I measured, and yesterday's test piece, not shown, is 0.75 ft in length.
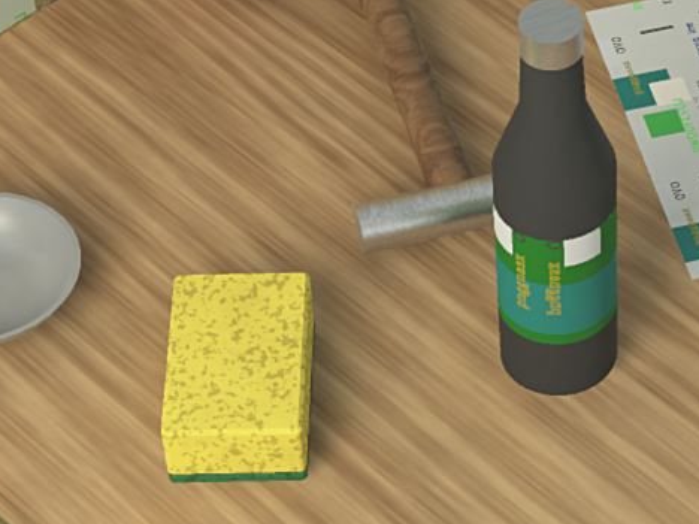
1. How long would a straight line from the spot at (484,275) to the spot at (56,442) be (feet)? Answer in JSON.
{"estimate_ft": 0.8}
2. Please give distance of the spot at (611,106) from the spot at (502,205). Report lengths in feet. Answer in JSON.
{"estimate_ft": 0.8}
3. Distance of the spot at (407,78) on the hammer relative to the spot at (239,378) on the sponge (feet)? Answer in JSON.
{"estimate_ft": 0.8}
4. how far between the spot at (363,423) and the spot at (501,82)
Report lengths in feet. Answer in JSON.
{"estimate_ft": 0.8}
